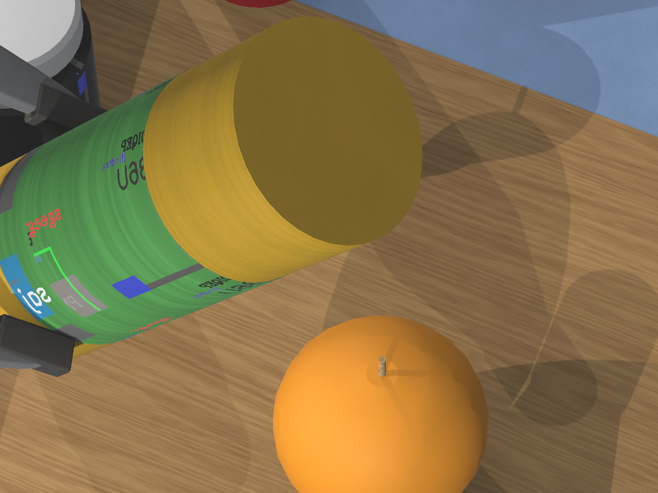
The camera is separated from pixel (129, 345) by 1021 mm.
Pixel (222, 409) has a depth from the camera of 1006 mm.
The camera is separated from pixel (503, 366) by 1016 mm.
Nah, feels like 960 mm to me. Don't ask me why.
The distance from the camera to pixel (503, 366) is 1016 mm.
